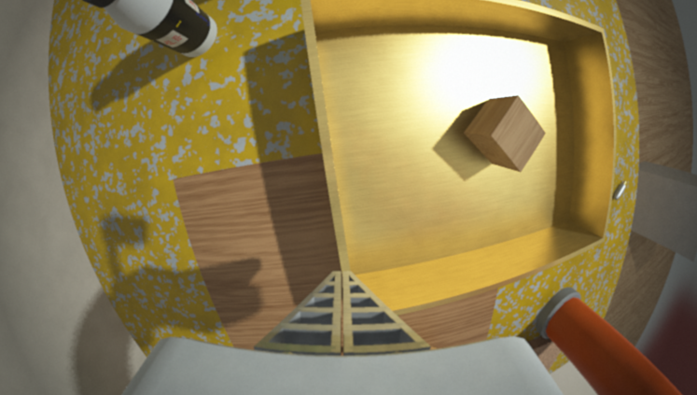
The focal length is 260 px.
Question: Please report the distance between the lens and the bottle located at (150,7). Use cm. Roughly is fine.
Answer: 9 centimeters

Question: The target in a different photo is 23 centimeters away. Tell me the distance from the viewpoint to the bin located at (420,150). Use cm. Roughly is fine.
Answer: 22 centimeters

